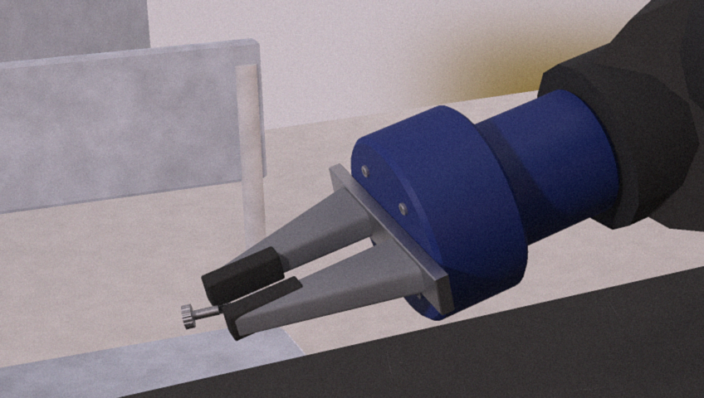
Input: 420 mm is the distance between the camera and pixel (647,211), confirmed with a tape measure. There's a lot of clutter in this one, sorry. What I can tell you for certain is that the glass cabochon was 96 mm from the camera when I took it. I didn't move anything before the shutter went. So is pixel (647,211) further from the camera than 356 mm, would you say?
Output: yes
